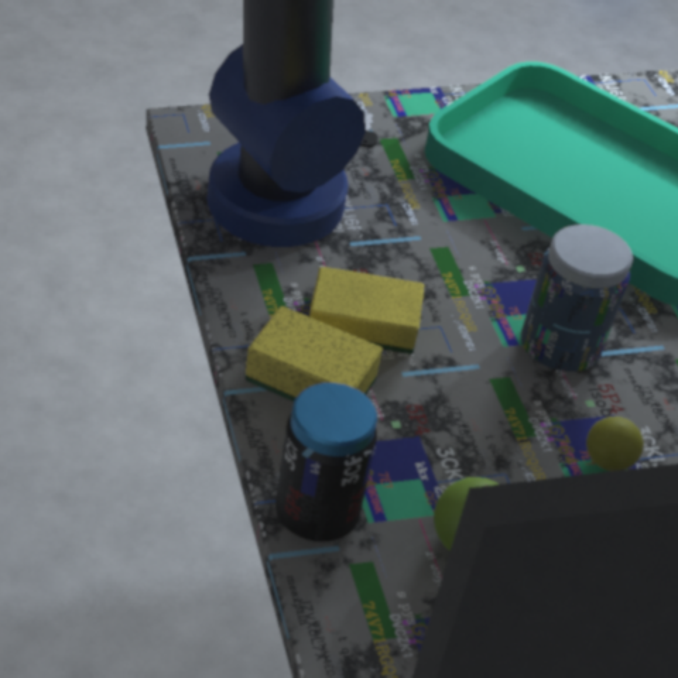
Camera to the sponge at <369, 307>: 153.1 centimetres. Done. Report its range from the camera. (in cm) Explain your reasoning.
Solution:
Depth = 153.1 cm (from the question)
There's nothing to calculate: the depth is 153.1 cm.
